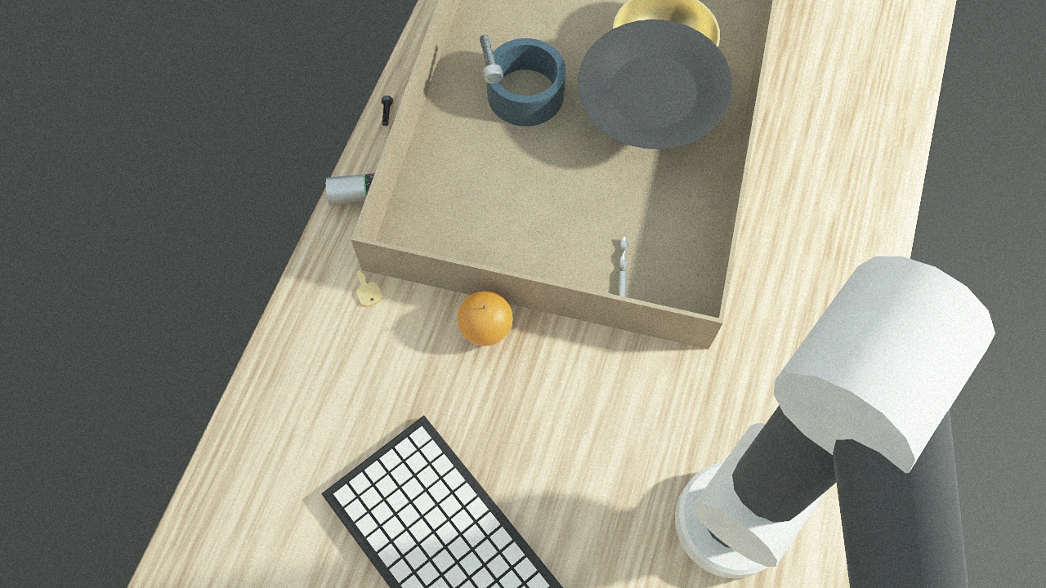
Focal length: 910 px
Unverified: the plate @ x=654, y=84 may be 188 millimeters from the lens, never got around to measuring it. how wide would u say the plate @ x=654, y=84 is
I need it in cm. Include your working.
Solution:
Depth: about 106.0 cm
Endpoints: (578, 84), (731, 84)
Span in pixels = 731 - 578 = 153 px
Physical span = depth * span in pixels / focal length = 106.0 * 153 / 910 = 17.8 cm
